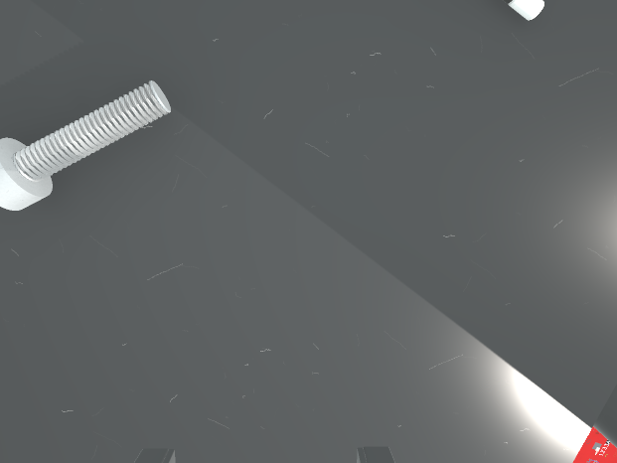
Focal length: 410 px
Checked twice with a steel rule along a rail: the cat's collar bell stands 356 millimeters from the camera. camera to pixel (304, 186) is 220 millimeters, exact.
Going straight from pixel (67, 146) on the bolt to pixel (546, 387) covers 299 millimeters.
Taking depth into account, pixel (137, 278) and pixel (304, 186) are 105 millimeters apart.
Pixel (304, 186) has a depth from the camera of 220 millimeters.
